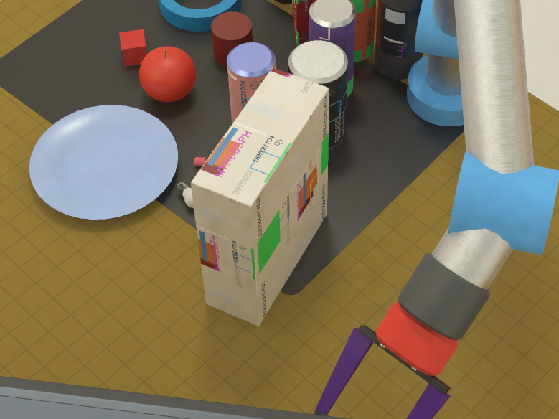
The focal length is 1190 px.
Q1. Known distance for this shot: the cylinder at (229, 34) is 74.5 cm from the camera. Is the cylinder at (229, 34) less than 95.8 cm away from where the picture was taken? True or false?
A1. True

